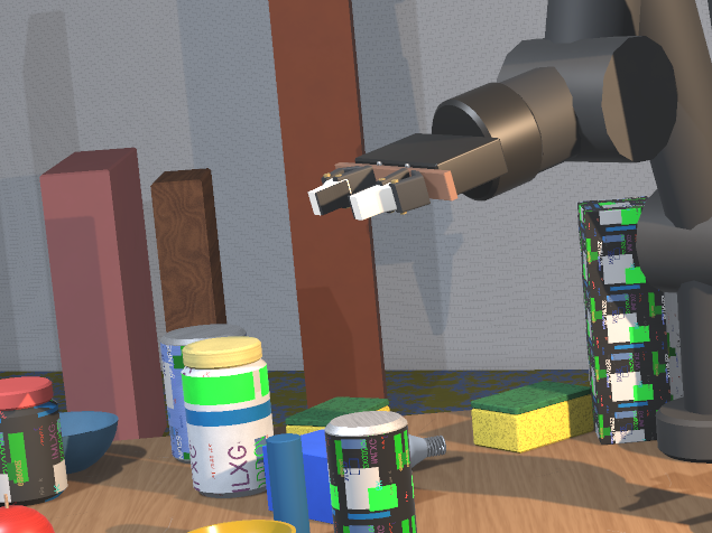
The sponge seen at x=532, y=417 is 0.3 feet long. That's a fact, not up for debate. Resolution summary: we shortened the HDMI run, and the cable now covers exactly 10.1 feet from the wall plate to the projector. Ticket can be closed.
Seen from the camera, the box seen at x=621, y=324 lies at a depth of 5.2 feet.
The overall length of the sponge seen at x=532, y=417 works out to 0.3 feet.
